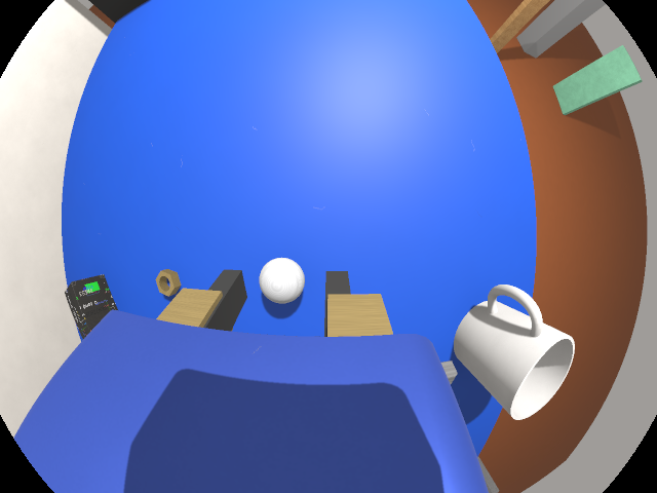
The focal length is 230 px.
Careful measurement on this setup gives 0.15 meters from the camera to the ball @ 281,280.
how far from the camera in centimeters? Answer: It's 15 cm away.
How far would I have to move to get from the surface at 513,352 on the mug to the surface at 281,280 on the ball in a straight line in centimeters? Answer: 17.1 cm
